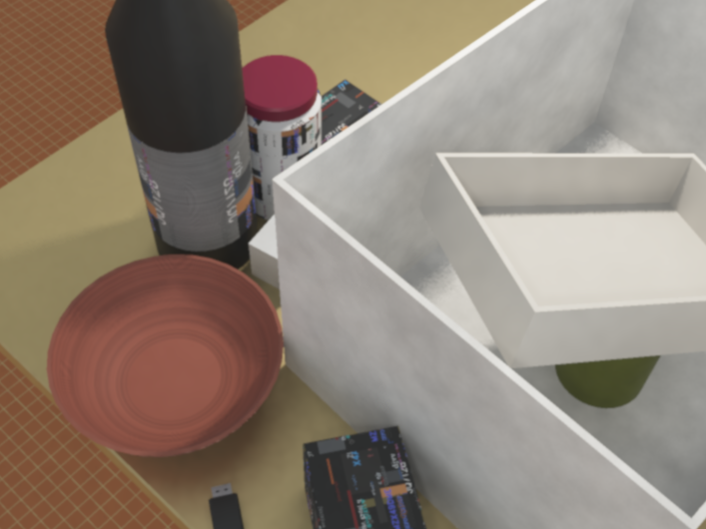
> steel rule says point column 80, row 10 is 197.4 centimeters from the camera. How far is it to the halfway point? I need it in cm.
98.7 centimeters
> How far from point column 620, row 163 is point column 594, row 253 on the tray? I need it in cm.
7 centimeters
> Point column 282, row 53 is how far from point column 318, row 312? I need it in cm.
37.2 centimeters
